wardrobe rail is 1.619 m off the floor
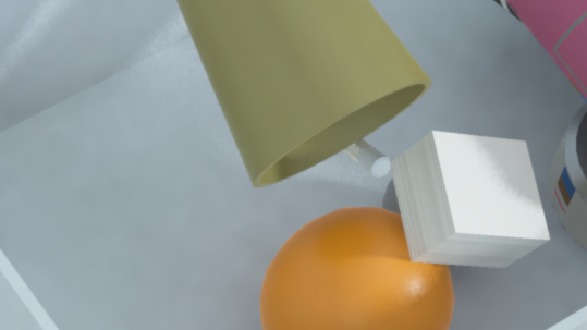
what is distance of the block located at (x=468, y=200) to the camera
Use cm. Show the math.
True span ≈ 5.5 cm
Opposite edges: (400, 214), (535, 184)
Span in pixels = sqrt((535 - 400)^2 + (214 - 184)^2) = 138 px
Focal length ≈ 1730 px
Distance = focal length * true span / span in pixels = 1730 * 5.5 / 138 = 68.9 cm
